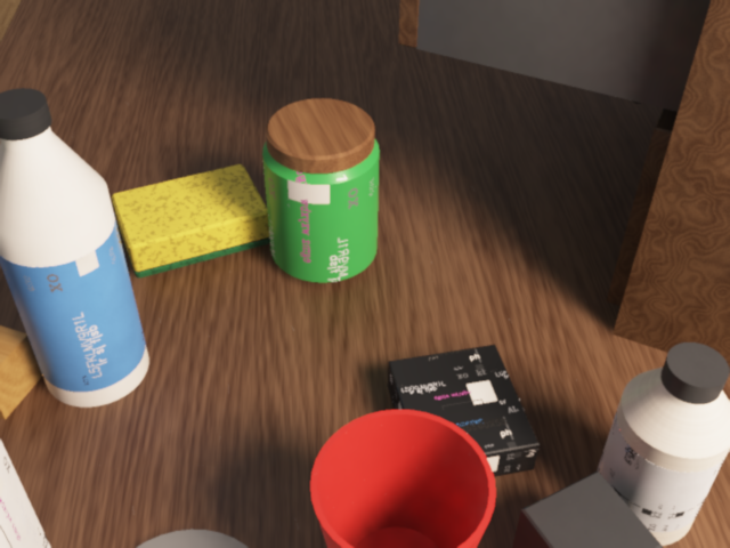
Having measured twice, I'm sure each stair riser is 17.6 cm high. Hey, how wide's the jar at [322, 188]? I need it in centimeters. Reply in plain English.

Just about 7.9 cm.

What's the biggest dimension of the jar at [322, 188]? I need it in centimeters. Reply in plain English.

Maybe 13.3 cm.

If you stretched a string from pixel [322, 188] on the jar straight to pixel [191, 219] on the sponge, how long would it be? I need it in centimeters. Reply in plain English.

I'd say 12.5 cm.

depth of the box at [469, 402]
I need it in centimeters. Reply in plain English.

It's about 52.9 cm away.

